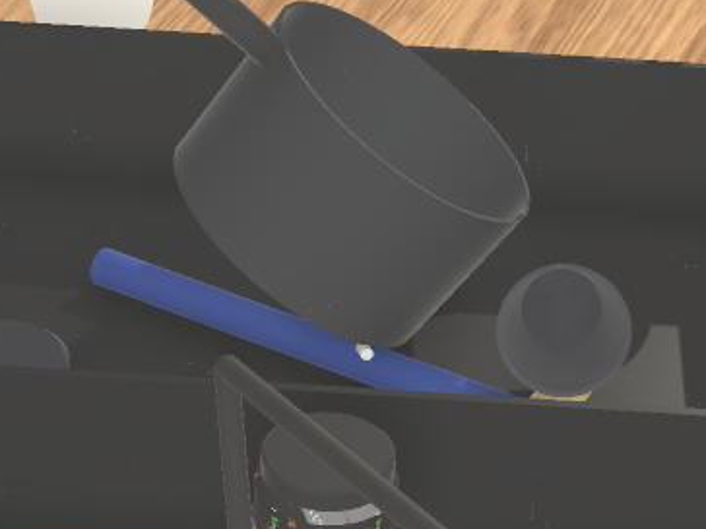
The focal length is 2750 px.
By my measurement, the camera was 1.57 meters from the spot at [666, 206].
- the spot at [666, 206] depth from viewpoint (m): 1.57
